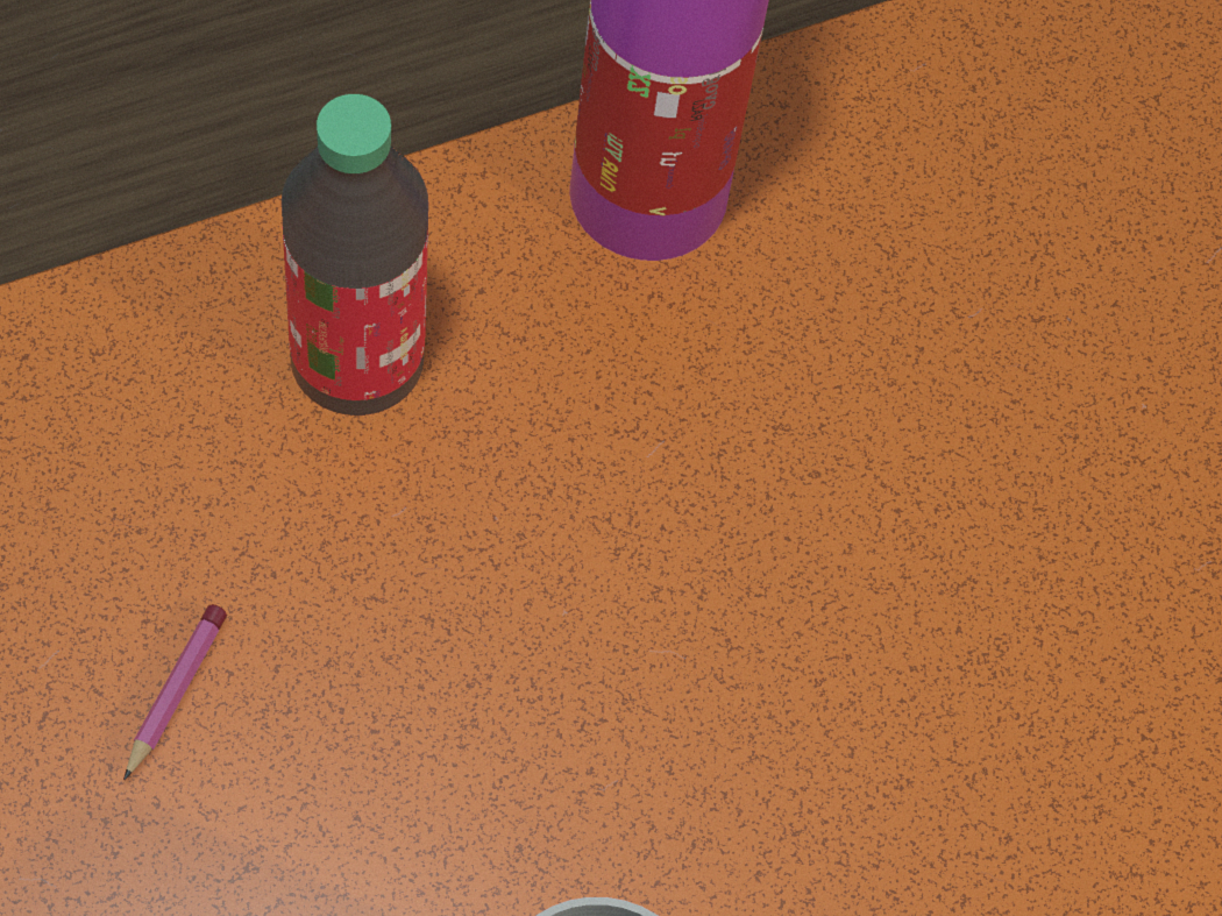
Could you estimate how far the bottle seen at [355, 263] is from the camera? 116.7 cm
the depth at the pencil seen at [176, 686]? 121.3 cm
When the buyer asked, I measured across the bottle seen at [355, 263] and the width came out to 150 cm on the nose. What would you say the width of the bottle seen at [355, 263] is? It looks closer to 6 cm, so I'd double-check that 150 cm.
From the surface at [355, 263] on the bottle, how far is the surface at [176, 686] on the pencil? 20.2 cm
